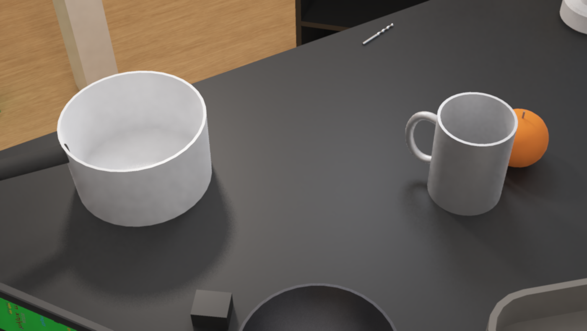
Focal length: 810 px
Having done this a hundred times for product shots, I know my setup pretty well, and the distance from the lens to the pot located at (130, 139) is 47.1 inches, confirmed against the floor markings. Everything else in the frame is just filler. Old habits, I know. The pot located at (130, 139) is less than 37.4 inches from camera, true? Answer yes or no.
No.
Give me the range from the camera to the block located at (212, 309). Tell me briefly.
It's 37.8 inches away.
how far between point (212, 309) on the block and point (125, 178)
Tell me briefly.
Straight line: 7.9 inches.
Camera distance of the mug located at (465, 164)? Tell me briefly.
It's 40.1 inches away.
